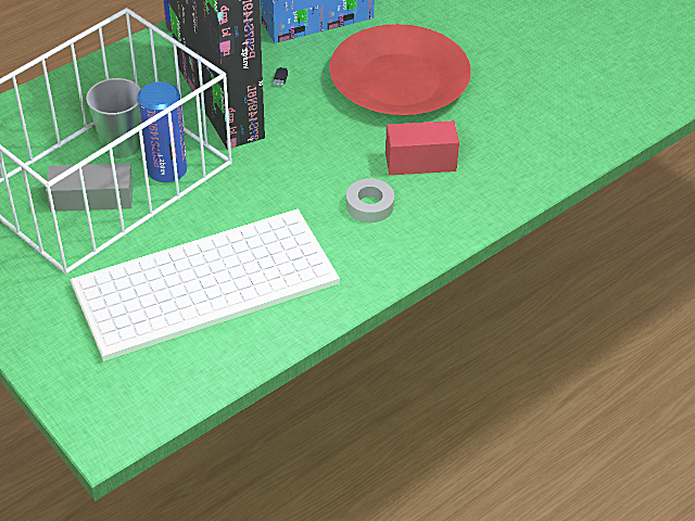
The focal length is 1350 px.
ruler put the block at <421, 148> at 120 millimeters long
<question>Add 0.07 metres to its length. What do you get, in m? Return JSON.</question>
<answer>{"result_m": 0.19}</answer>
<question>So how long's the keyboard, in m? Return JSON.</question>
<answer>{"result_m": 0.37}</answer>
